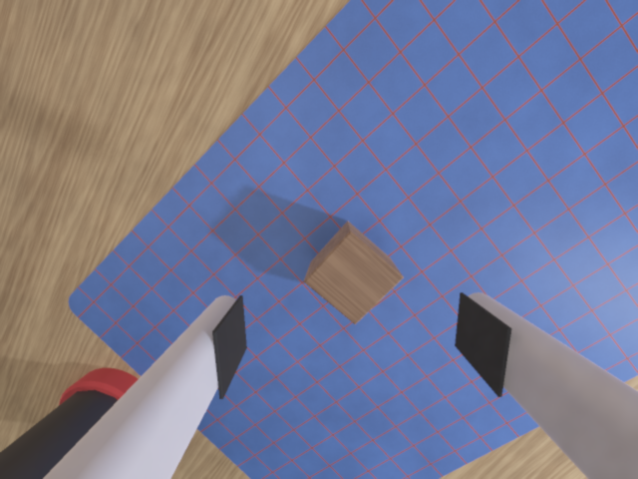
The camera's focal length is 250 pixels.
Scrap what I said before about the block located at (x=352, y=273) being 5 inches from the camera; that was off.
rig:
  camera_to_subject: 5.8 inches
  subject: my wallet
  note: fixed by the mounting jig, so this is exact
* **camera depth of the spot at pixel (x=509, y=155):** 7 inches.
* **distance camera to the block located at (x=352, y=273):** 7 inches.
